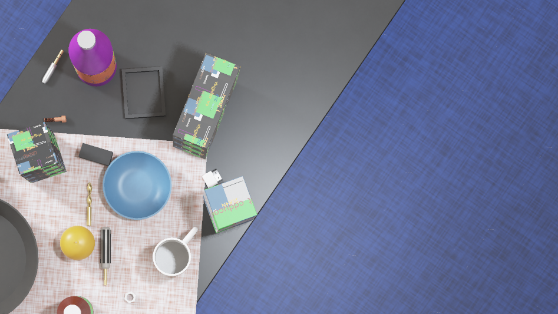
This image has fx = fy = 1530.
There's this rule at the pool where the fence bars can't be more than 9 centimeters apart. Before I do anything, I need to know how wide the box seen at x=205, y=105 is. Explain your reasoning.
Distance from the camera: about 263.1 cm
Edge pixels: (187, 98), (223, 113)
Apparent size = sqrt((223 - 187)^2 + (113 - 98)^2) = 39 px
Actual size = distance from the camera * apparent size / focal length = 263.1 * 39 / 1530 = 6.7 cm
